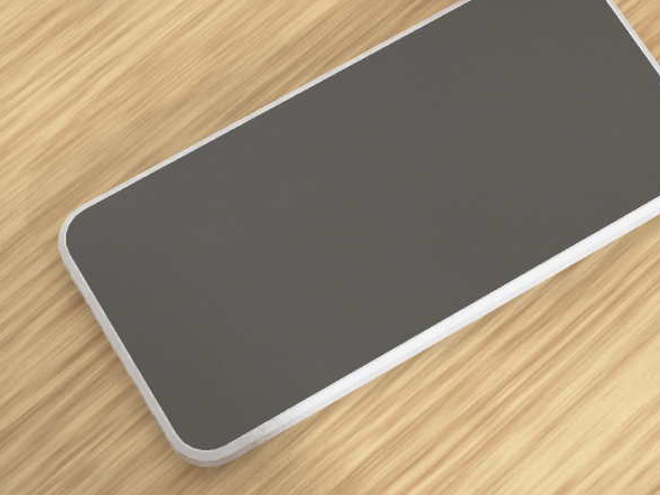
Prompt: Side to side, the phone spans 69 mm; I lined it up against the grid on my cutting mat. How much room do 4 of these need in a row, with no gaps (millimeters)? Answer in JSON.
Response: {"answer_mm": 276}

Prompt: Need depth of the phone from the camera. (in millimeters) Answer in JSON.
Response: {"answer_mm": 567}

